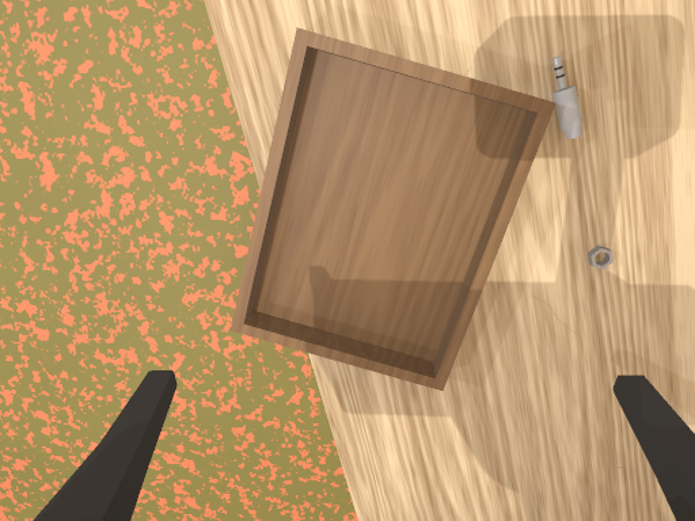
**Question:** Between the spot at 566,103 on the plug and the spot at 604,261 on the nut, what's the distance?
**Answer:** My estimate is 0.08 m.

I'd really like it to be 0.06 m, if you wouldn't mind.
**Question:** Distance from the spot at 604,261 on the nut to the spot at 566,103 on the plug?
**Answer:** roughly 0.08 m

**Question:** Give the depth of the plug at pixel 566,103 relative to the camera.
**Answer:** Close to 0.22 m.

